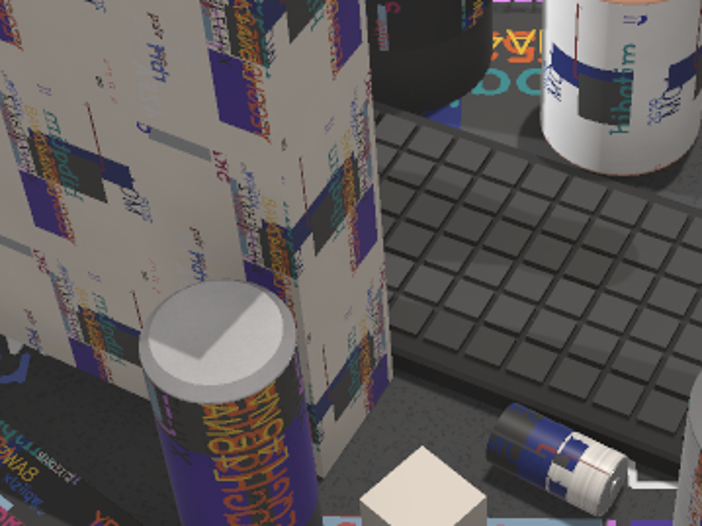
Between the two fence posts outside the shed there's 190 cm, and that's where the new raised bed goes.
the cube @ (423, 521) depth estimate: 65 cm
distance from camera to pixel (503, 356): 72 cm
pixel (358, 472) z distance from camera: 71 cm
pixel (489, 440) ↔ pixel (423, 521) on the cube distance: 5 cm
